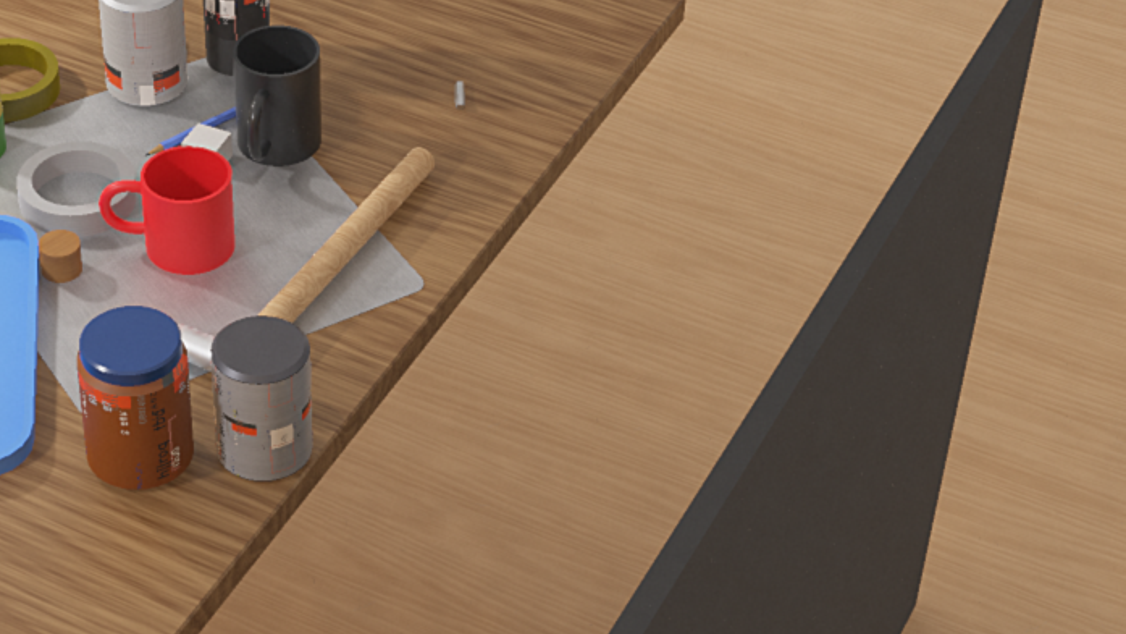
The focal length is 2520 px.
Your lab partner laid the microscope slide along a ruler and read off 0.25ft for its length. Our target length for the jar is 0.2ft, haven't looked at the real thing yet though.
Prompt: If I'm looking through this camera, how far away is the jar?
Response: 6ft

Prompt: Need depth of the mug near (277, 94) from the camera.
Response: 7.1ft

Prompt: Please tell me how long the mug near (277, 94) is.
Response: 0.4ft

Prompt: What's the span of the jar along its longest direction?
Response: 0.5ft

